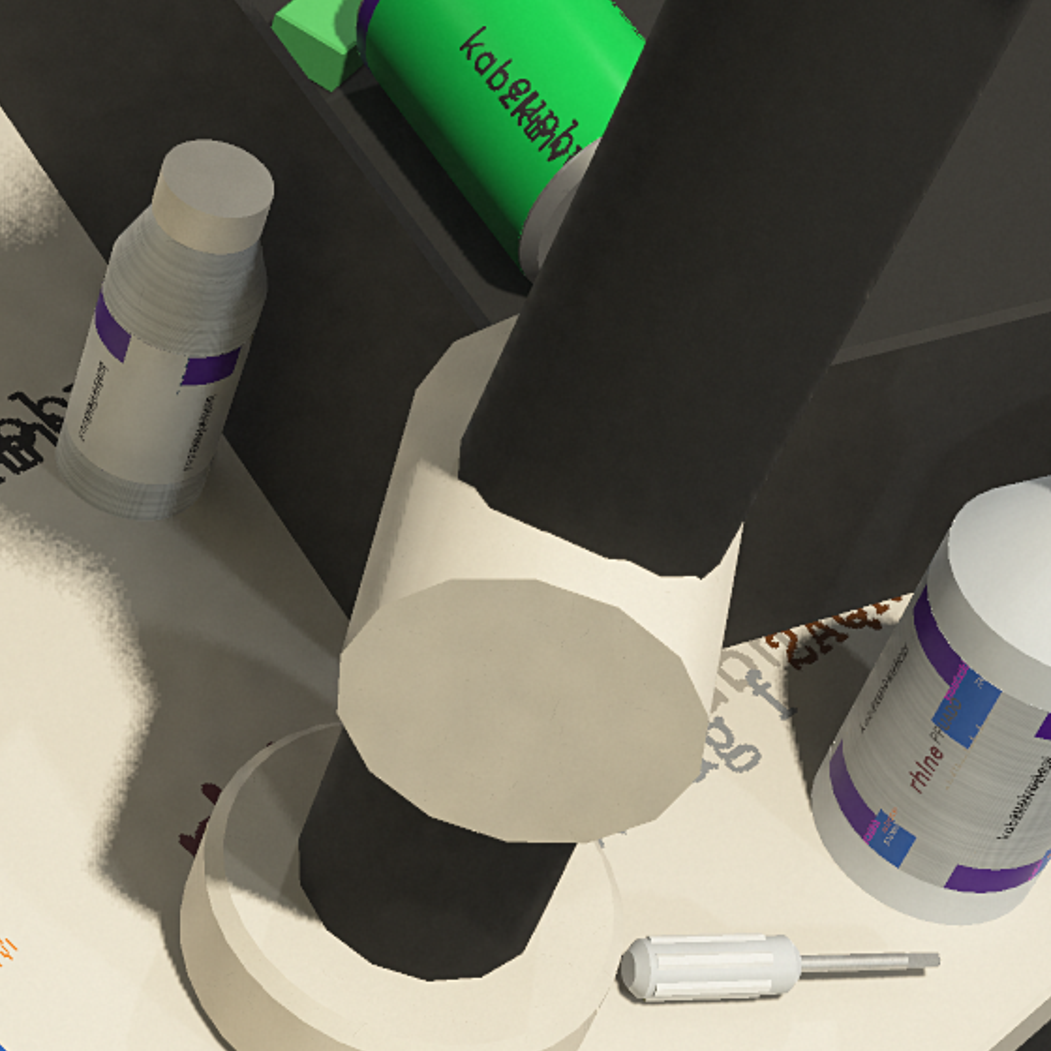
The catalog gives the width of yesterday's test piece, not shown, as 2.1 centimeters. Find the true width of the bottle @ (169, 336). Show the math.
Distance ≈ 96.1 cm
Edge pixels: (97, 307), (246, 352)
Apparent span = sqrt((246 - 97)^2 + (352 - 307)^2) = 156 px
Focal length ≈ 3590 px
Actual span = distance * apparent span / focal length = 96.1 * 156 / 3590 = 4.2 cm
